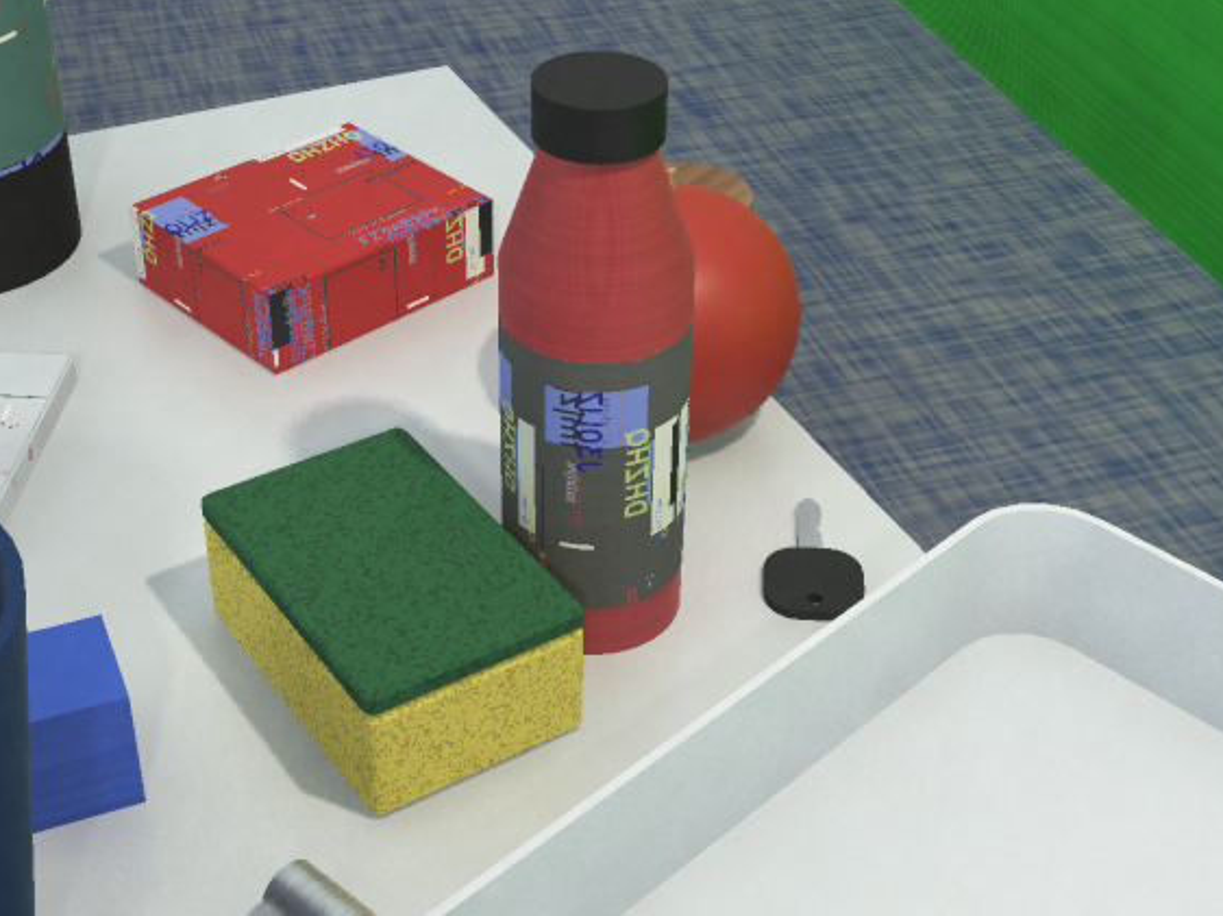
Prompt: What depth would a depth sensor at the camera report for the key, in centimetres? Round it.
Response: Around 52 cm.

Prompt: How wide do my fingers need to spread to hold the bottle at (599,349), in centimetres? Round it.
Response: Looks like 4 cm.

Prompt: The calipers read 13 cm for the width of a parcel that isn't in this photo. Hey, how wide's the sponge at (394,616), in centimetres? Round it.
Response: The sponge at (394,616): about 7 cm.

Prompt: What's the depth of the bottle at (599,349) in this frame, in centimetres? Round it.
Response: Its depth is about 45 cm.

